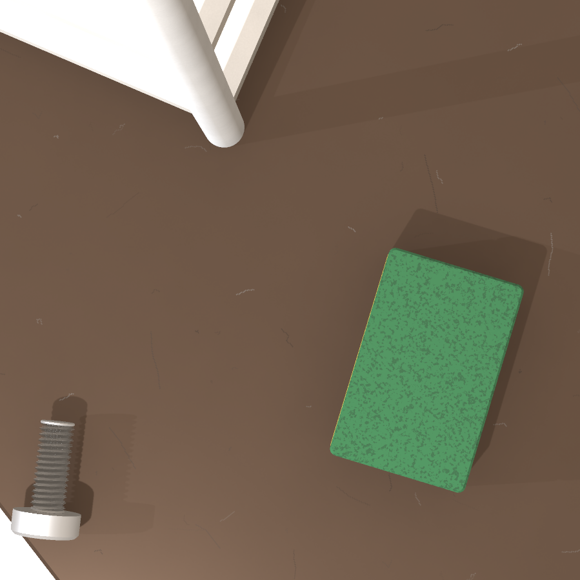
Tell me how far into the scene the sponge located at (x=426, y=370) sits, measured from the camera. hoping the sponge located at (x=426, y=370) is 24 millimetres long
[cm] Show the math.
Actual size ≈ 9.5 cm
Edges: (395, 473), (458, 267)
Size in pixels = √((458 − 395)² + (473 − 267)²) = 215 px
Focal length ≈ 1780 px
Depth = focal length × actual size / size in pixels = 1780 × 9.5 / 215 = 78.7 cm
